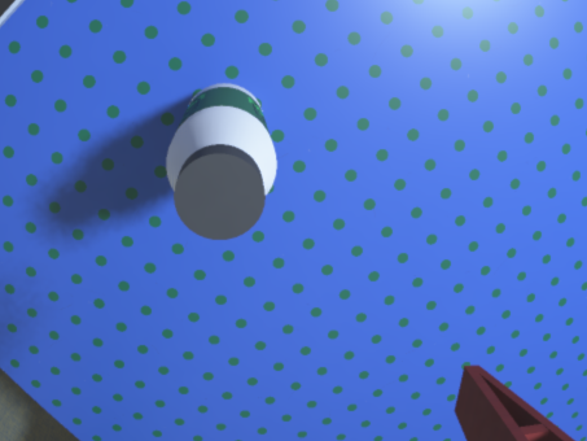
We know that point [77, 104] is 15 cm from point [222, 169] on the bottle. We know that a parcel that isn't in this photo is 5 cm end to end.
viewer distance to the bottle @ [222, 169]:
17 cm
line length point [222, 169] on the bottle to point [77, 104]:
15 cm
